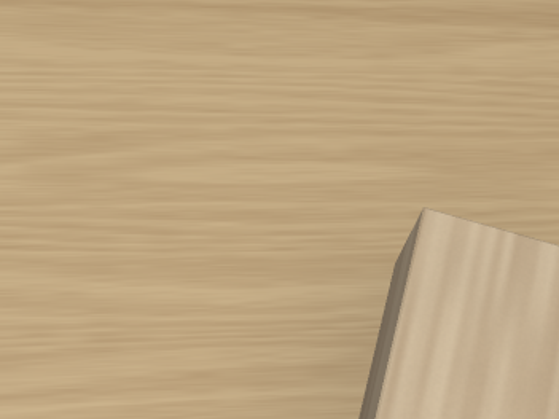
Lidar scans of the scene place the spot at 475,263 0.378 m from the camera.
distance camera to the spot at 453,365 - 0.365 m
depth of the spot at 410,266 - 0.376 m
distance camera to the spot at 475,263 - 0.378 m
